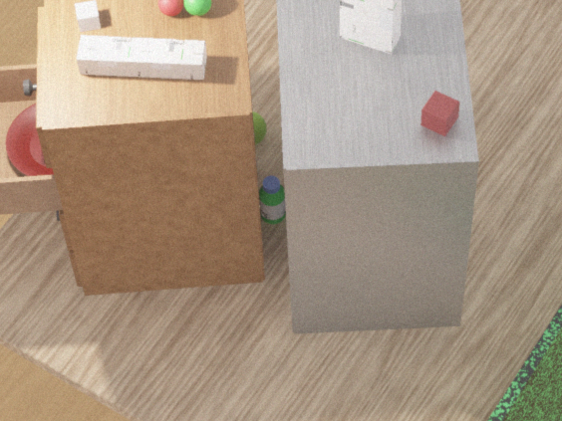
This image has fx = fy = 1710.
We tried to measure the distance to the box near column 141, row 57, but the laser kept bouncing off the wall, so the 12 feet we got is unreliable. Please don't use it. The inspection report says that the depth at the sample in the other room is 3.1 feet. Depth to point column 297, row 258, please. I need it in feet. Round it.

9 feet

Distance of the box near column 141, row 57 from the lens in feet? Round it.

9 feet

